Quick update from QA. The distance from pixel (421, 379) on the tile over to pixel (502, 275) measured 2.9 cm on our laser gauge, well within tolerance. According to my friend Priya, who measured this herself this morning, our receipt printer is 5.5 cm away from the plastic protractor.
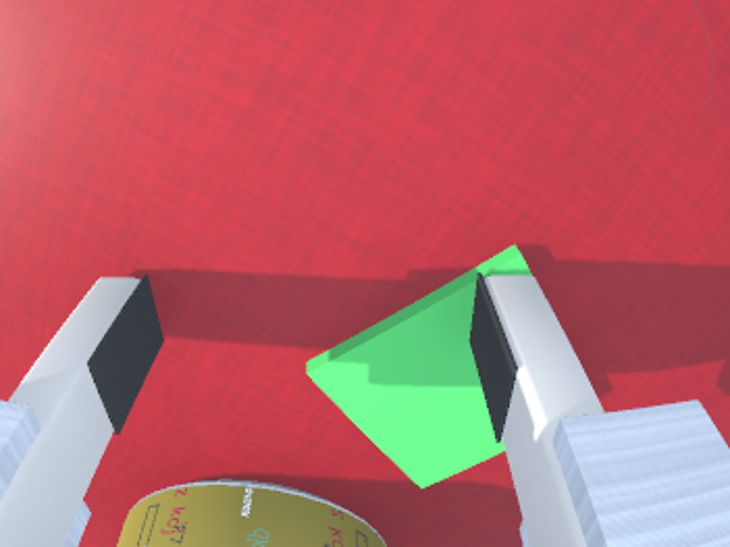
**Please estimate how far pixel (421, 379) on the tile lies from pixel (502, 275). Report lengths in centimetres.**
2.9

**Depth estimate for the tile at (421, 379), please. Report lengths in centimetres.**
10.9

